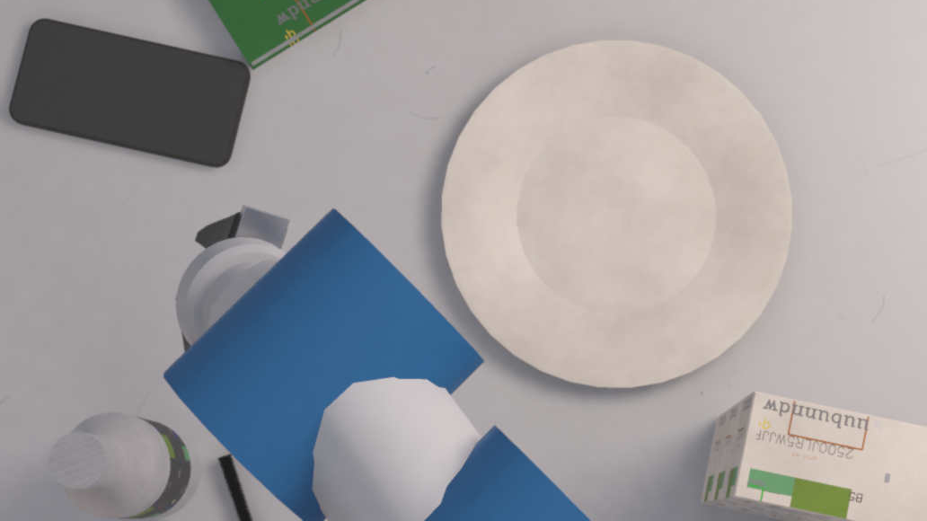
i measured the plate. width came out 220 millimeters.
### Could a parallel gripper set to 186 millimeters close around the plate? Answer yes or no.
no

